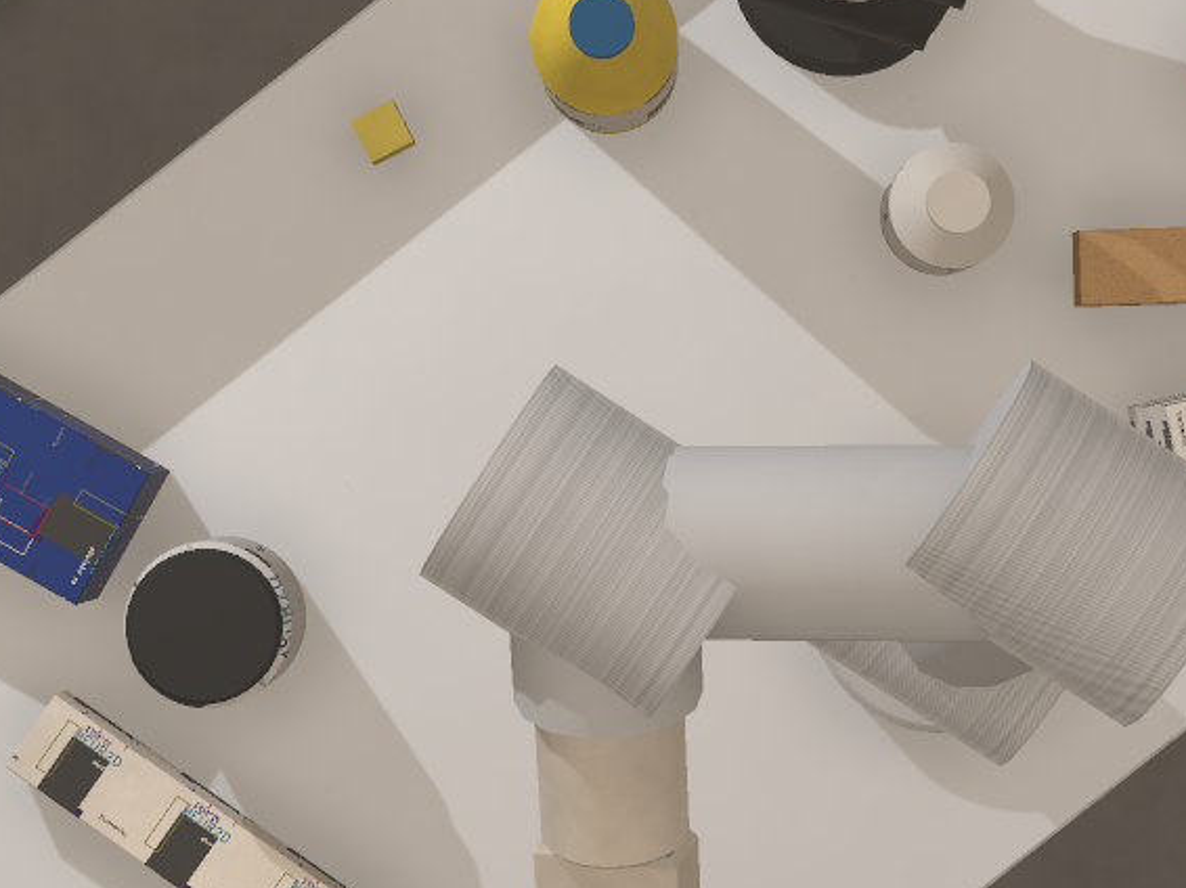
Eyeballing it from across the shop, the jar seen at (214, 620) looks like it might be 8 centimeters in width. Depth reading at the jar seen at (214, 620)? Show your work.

Physical span ≈ 9.5 cm
Opposite edges: (128, 651), (303, 593)
Apparent span = √((303 − 128)² + (651 − 593)²) = 184 px
Focal length ≈ 3910 px
Depth = focal length × physical span / apparent span = 3910 × 9.5 / 184 = 201.9 cm
